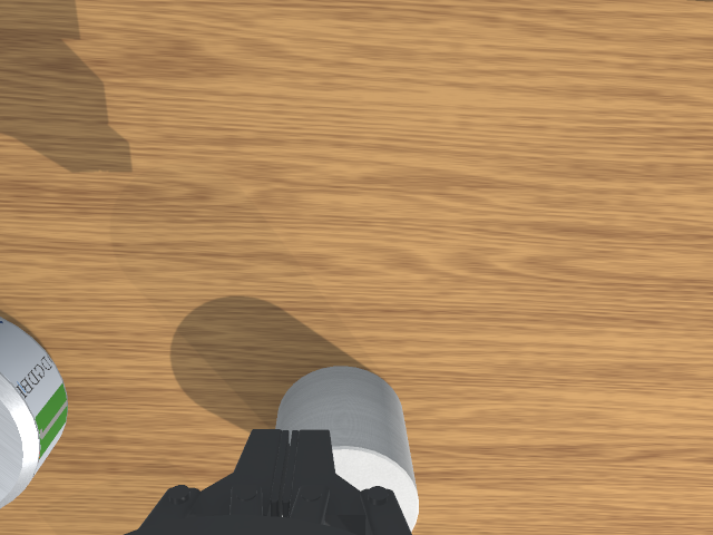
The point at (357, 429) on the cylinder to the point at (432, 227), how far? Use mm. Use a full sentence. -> Going straight from the point at (357, 429) on the cylinder to the point at (432, 227) covers 83 millimeters.
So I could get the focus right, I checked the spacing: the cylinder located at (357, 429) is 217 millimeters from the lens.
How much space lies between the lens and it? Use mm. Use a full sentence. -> The depth of the cylinder located at (357, 429) is 217 millimeters.
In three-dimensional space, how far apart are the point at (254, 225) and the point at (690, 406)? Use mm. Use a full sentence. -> A straight line from the point at (254, 225) to the point at (690, 406) would be 212 millimeters long.
